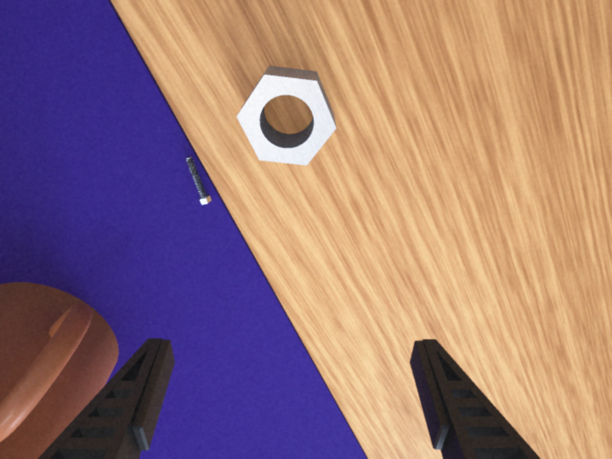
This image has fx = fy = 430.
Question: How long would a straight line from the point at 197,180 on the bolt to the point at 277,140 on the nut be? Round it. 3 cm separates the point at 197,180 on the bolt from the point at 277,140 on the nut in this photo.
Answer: 3 cm

